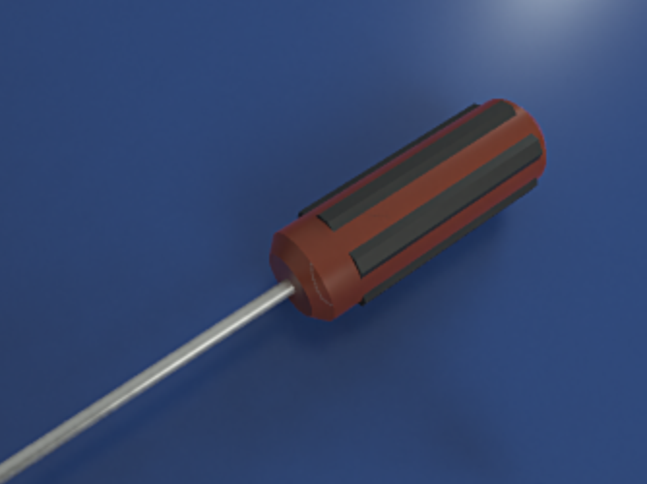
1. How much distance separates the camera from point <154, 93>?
Approximately 15.4 centimetres.
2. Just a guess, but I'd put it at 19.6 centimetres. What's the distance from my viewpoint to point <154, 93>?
I'd say 15.4 centimetres.
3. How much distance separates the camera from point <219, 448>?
The camera is 12 centimetres from point <219, 448>.
